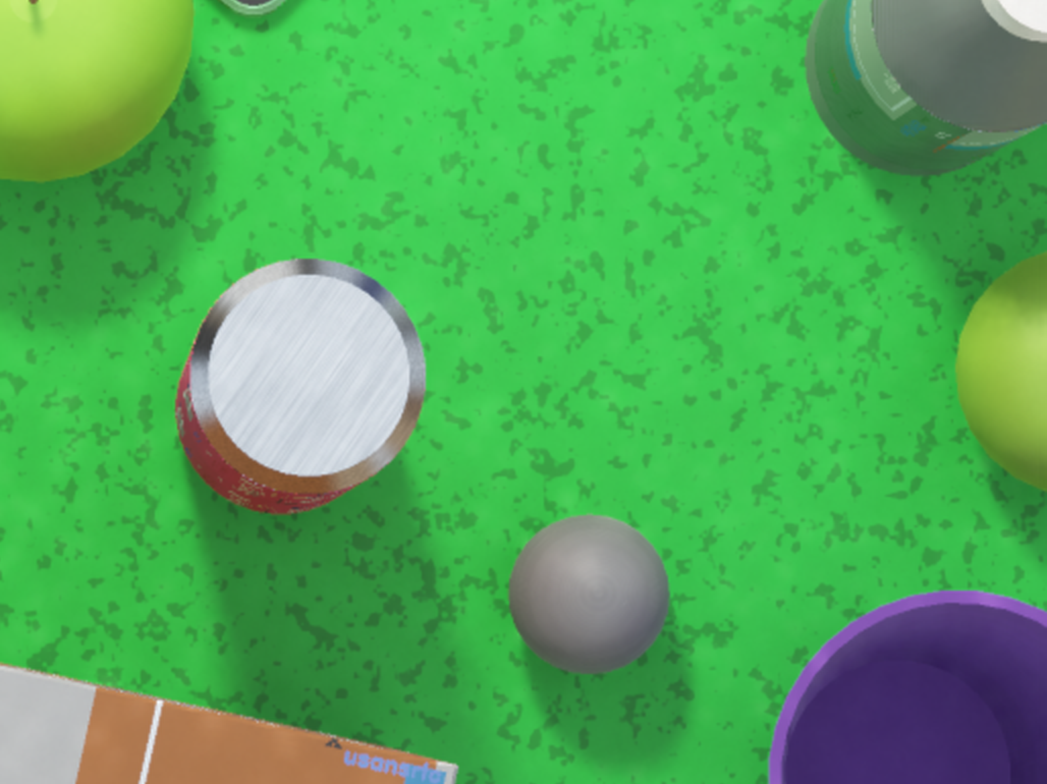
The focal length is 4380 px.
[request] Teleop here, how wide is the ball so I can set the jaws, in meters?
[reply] 0.039
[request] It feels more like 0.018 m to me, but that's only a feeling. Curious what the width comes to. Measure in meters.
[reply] 0.039
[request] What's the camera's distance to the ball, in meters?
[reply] 1.069
